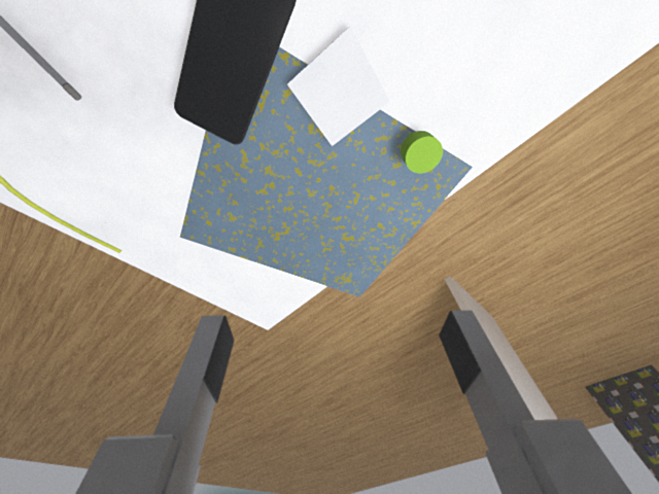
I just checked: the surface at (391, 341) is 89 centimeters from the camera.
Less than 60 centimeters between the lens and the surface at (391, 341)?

Nope.

